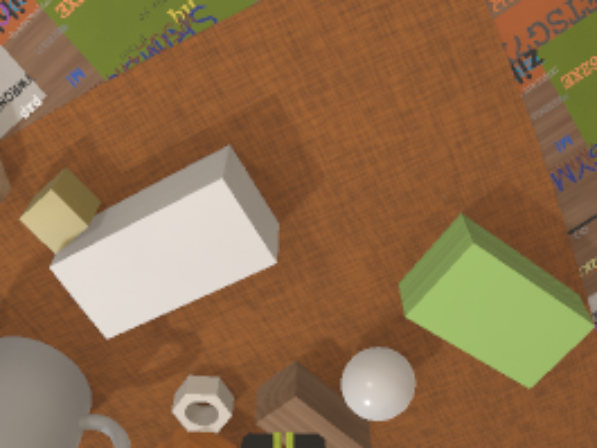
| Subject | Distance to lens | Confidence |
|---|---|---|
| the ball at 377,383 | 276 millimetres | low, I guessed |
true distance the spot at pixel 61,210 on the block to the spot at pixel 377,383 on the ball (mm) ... 191
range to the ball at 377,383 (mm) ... 386
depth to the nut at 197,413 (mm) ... 438
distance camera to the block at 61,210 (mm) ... 346
